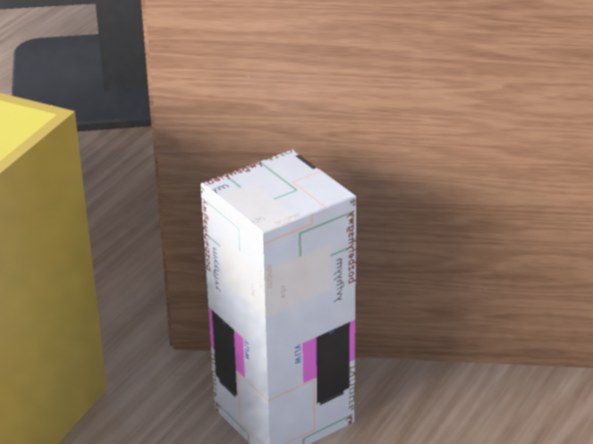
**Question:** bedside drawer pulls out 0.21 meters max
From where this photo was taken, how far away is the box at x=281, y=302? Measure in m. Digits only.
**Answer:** 0.906

